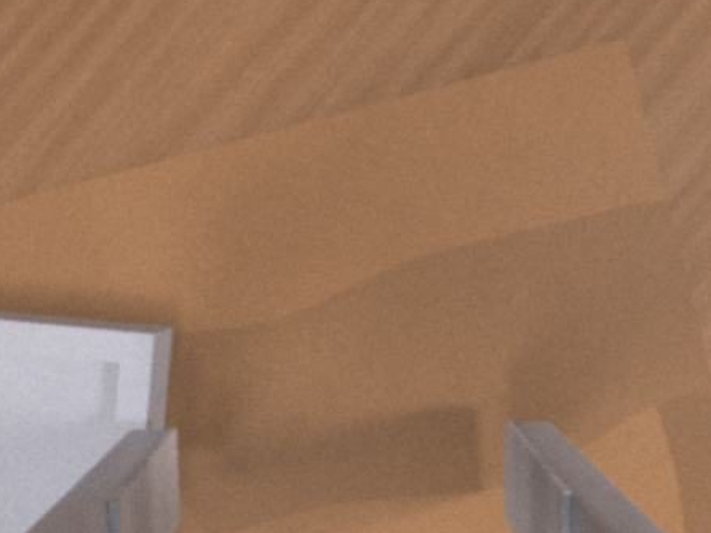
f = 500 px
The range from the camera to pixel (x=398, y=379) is 13.5 centimetres.
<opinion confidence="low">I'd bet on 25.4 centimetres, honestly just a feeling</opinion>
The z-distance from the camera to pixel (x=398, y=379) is 13.5 centimetres.
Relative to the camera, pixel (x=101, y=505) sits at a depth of 8.5 centimetres.
